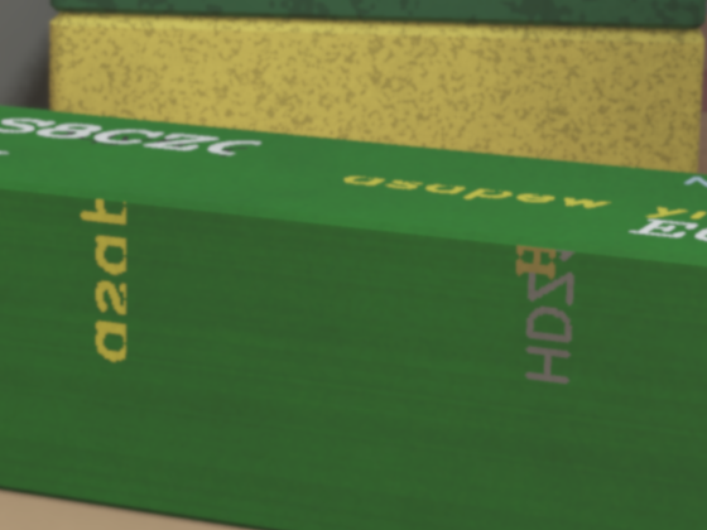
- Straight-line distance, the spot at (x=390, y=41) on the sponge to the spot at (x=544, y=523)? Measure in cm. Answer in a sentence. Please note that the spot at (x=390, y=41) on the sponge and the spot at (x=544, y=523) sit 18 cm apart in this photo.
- Measured in 3D, the distance from the spot at (x=390, y=41) on the sponge to the spot at (x=544, y=523) is 18 cm.
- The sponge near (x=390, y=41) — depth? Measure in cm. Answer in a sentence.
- The depth of the sponge near (x=390, y=41) is 46.3 cm.
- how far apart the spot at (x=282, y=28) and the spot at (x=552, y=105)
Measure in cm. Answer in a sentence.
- Measured in 3D, the distance from the spot at (x=282, y=28) to the spot at (x=552, y=105) is 4.5 cm.
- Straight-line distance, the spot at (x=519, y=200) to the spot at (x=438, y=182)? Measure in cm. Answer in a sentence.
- A string stretched from the spot at (x=519, y=200) to the spot at (x=438, y=182) would measure 1.2 cm.
